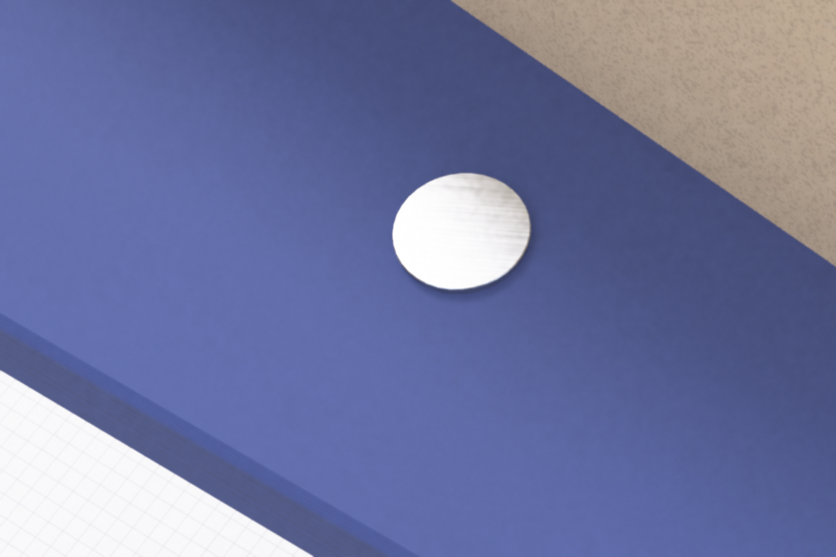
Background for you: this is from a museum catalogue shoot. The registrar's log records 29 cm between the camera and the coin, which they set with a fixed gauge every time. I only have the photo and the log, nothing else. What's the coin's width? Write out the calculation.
Distance from the camera = 29.0 cm (given)
Opposite edges: (392, 233), (530, 233)
Apparent size = 530 − 392 = 138 px
Focal length ≈ 1950 px
Actual size = distance from the camera × apparent size / focal length = 29.0 × 138 / 1950 = 2.1 cm
